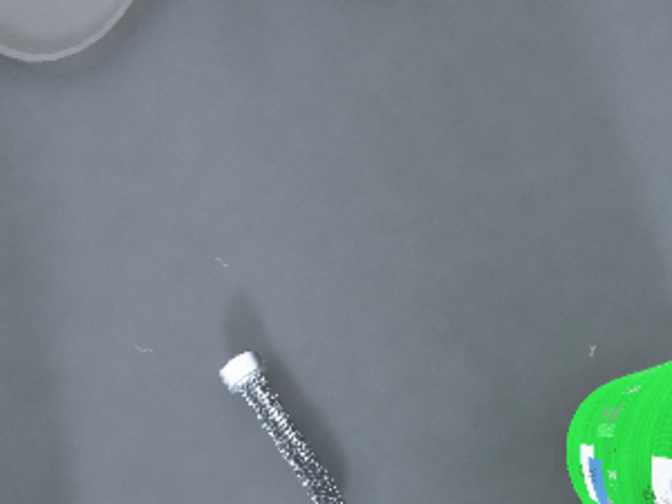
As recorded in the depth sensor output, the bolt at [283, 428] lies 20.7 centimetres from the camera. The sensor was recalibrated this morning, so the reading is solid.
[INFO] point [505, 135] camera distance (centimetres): 23.2
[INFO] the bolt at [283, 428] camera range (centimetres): 20.7
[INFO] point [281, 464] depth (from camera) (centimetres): 21.5
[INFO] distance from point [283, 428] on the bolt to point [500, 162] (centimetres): 13
